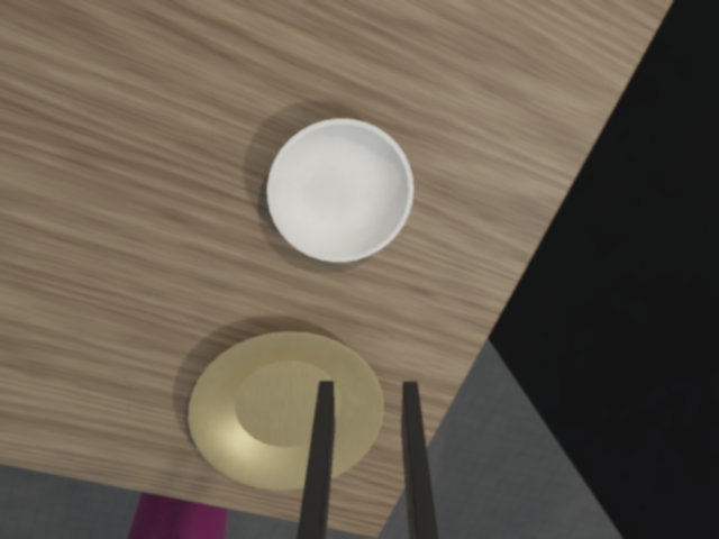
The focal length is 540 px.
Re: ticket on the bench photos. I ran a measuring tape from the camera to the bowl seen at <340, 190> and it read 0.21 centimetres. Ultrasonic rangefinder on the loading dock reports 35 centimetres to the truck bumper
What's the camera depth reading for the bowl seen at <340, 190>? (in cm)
It looks closer to 36.3 centimetres, so I'd double-check that 0.21 centimetres.
